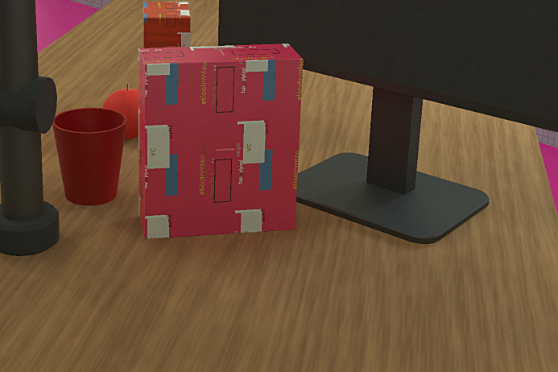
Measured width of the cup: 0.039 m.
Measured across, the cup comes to 0.039 m.
